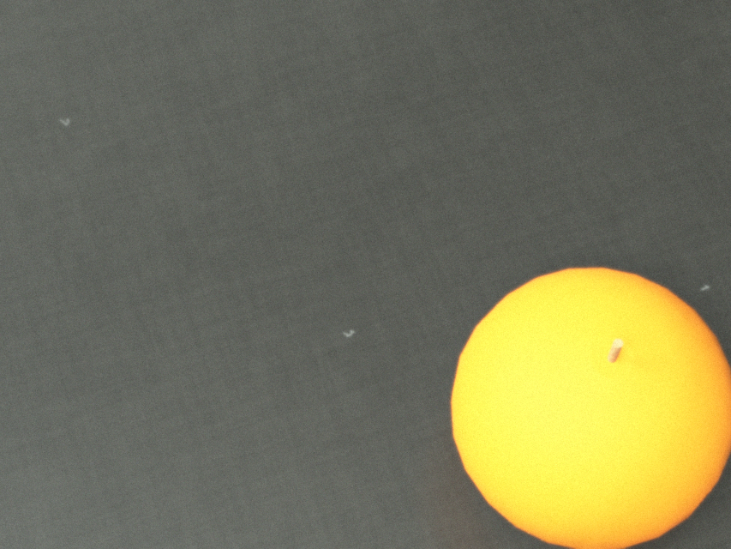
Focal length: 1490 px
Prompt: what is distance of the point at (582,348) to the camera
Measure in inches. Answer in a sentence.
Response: The z-distance from the camera to the point at (582,348) is 15.5 inches.

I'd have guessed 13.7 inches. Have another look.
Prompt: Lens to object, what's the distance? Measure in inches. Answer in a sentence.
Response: Along the camera's viewing axis, the point at (582,348) is 15.5 inches out.

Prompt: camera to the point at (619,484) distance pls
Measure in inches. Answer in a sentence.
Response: The point at (619,484) has a depth from the camera of 15.3 inches.

